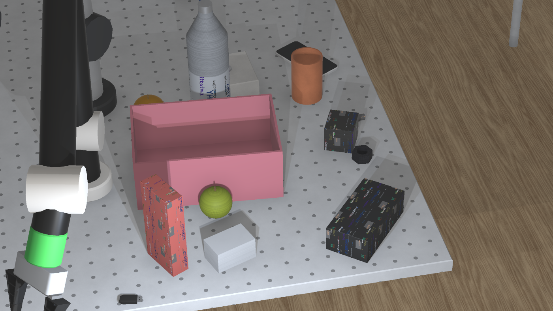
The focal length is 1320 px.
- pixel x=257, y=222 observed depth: 8.7 feet
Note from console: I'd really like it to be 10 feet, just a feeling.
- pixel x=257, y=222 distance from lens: 8.7 feet
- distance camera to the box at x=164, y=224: 8.1 feet
